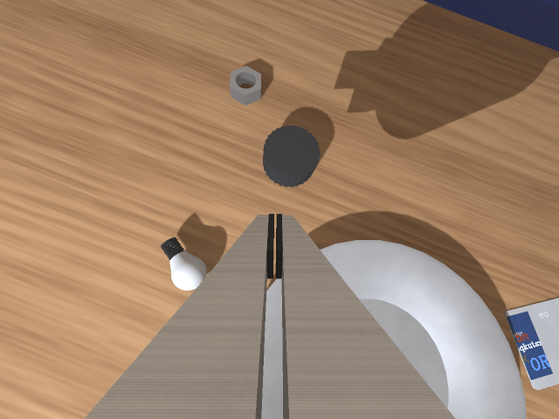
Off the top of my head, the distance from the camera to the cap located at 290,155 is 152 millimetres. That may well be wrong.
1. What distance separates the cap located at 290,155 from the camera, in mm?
198
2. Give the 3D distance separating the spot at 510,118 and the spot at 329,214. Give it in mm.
207
